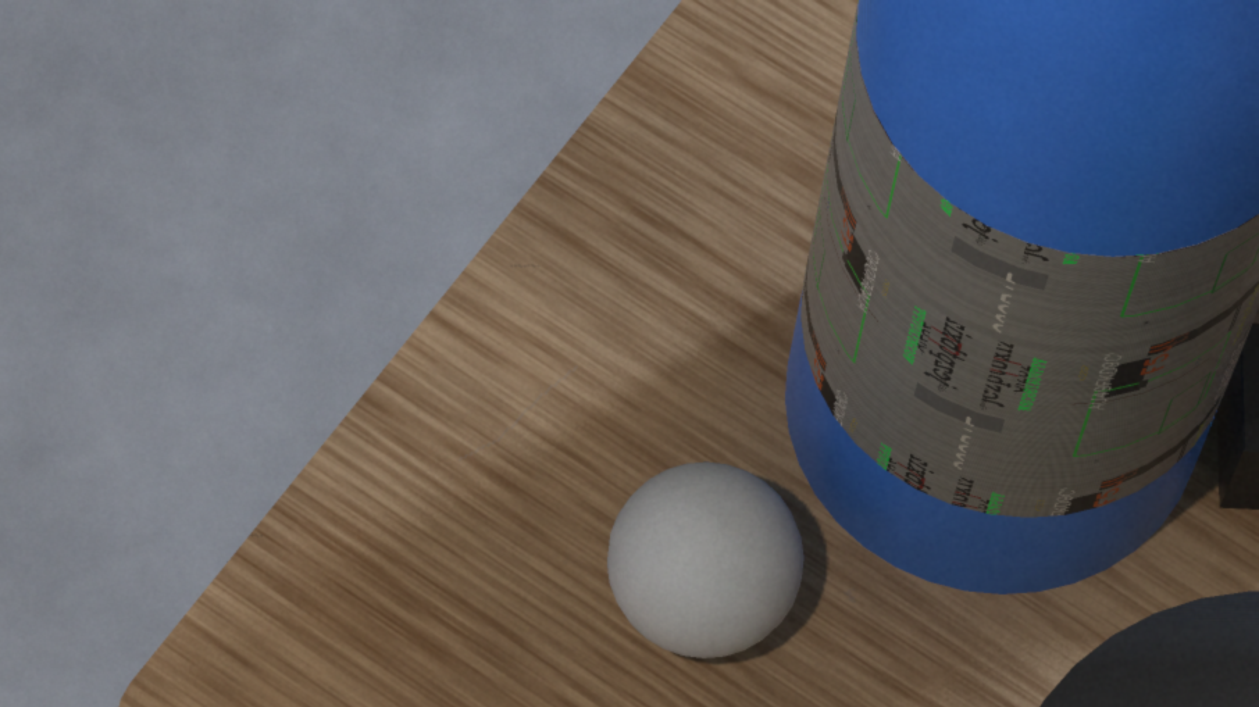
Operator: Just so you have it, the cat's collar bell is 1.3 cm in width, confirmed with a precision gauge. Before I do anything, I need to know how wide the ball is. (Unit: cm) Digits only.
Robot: 3.9
